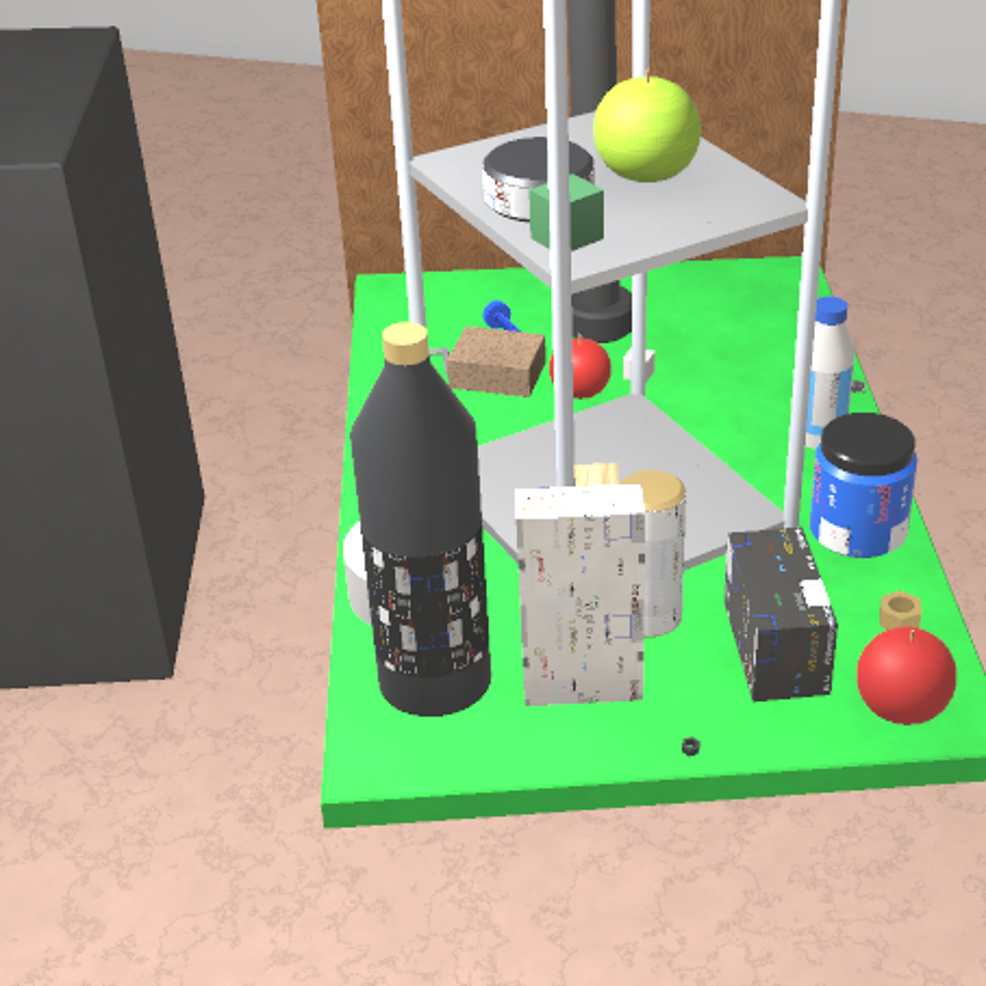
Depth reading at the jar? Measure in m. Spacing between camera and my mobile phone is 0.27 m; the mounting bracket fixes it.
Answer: 1.37 m
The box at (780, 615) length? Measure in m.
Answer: 0.14 m
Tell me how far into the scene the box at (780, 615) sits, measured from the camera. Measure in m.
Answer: 1.25 m
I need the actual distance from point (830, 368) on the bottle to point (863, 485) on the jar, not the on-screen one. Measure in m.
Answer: 0.17 m
